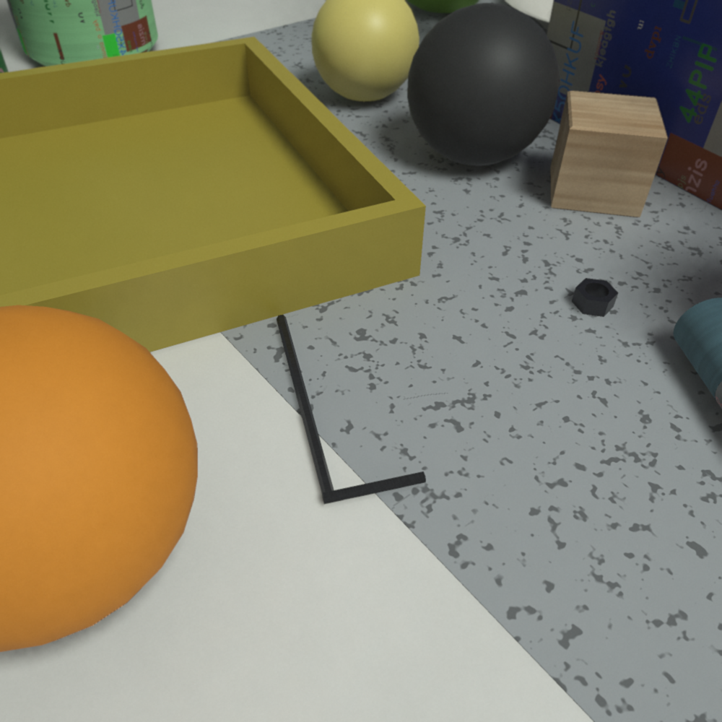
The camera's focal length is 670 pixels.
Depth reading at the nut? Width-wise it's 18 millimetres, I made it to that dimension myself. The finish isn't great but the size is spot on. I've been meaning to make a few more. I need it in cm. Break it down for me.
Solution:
Real span = 1.8 cm (as stated)
Edge pixels: (580, 283), (608, 311)
Apparent span = sqrt((608 - 580)^2 + (311 - 283)^2) = 40 px
Distance from the camera = focal length * real span / apparent span = 670 * 1.8 / 40 = 30.1 cm
